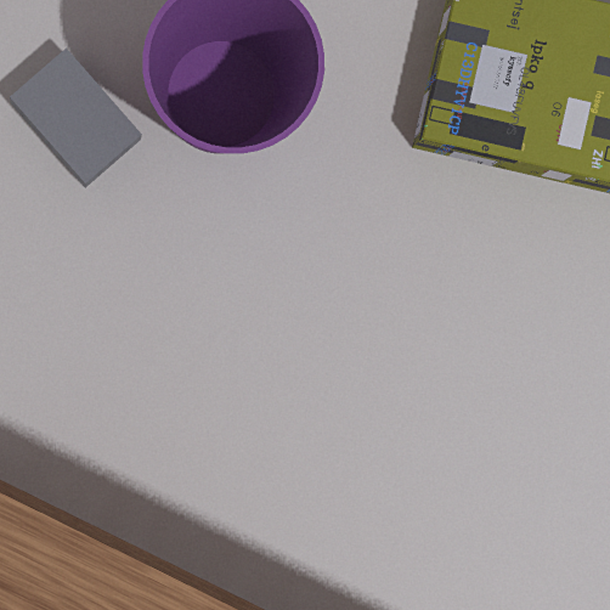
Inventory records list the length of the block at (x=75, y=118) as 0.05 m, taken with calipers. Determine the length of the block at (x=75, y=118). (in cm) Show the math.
Physical size = 5.0 cm (given)
So the length is 5.0 cm.
